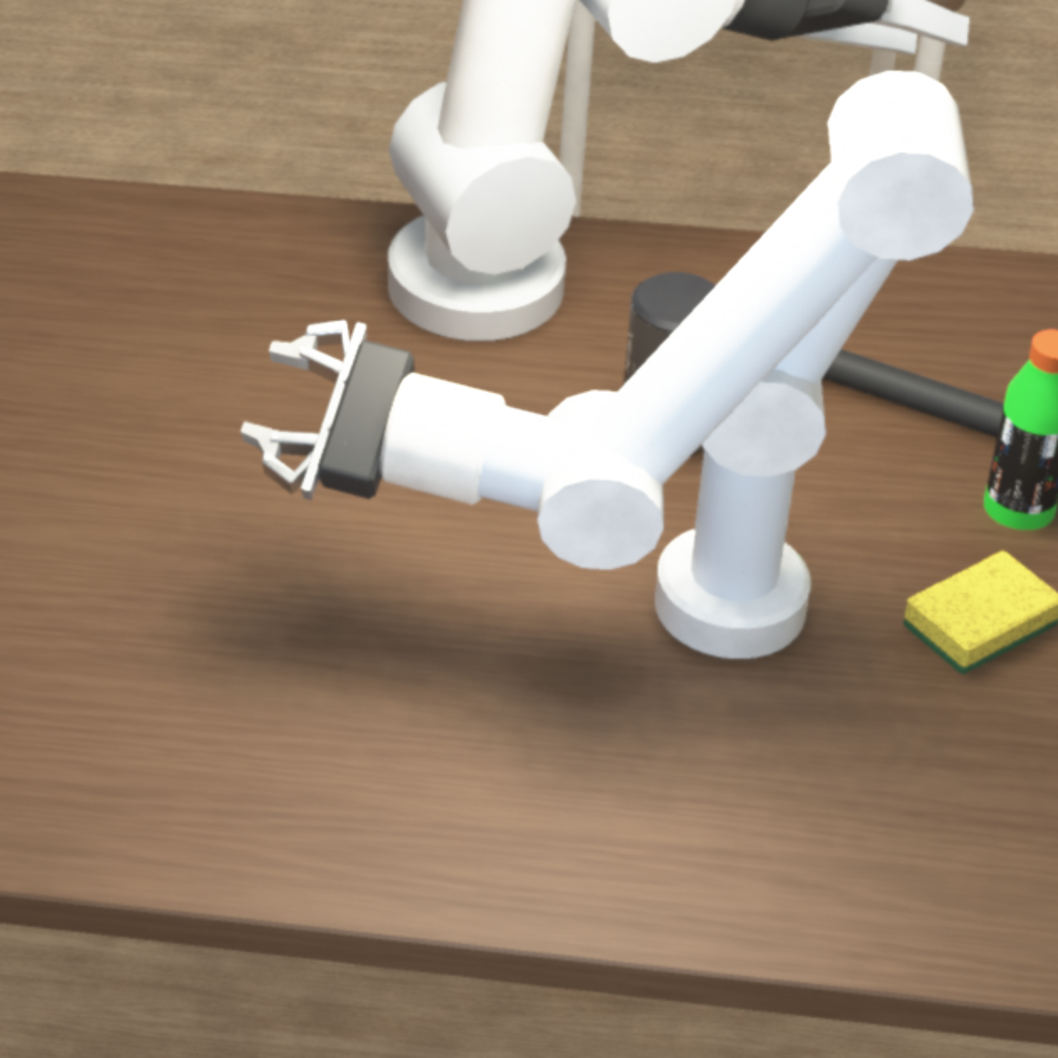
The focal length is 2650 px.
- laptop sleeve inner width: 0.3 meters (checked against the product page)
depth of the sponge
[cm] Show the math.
True span ~ 6.2 cm
Edge pixels: (962, 571), (1005, 652)
Apparent span = sqrt((1005 - 962)**2 + (652 - 571)**2) = 92 px
Distance from the camera = focal length * true span / apparent span = 2650 * 6.2 / 92 = 178.6 cm
